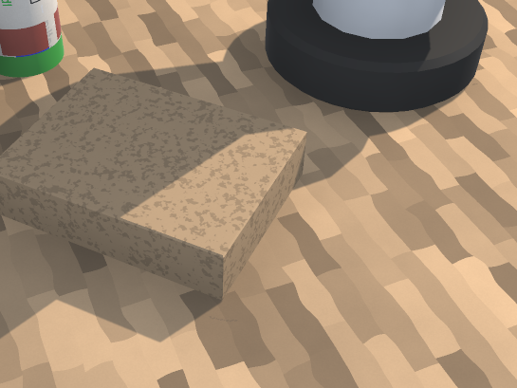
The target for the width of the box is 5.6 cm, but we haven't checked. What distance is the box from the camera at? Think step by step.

True span ≈ 13.5 cm
Opposite edges: (31, 126), (273, 219)
Apparent span = √((273 - 31)² + (219 - 126)²) = 259 px
Focal length ≈ 810 px
Depth = focal length · true span / apparent span = 810 · 13.5 / 259 = 42.2 cm
